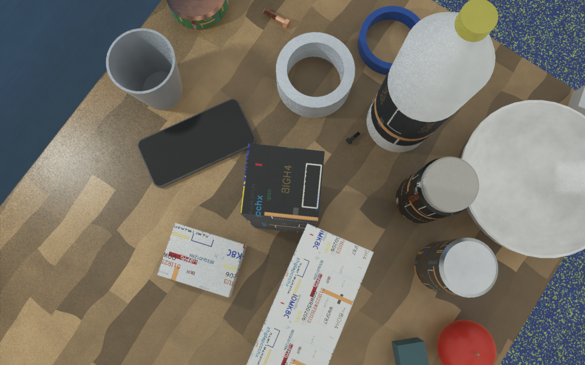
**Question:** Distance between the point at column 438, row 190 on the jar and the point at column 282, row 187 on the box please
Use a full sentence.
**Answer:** A string stretched from the point at column 438, row 190 on the jar to the point at column 282, row 187 on the box would measure 18.3 centimetres.

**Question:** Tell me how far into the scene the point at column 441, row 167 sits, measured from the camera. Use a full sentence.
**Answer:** The distance from the camera to the point at column 441, row 167 is 56.2 centimetres.

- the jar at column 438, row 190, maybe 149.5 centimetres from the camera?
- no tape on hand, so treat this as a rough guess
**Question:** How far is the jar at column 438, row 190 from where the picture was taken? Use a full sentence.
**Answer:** The camera is separated from the jar at column 438, row 190 by 55.8 centimetres.

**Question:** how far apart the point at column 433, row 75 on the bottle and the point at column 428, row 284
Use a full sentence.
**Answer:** The vector from the point at column 433, row 75 on the bottle to the point at column 428, row 284 has a length of 29 centimetres.

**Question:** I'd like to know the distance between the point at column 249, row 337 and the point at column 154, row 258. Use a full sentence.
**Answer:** Going straight from the point at column 249, row 337 to the point at column 154, row 258 covers 16.5 centimetres.

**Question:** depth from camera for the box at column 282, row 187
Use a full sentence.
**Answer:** The range from the camera to the box at column 282, row 187 is 48.6 centimetres.

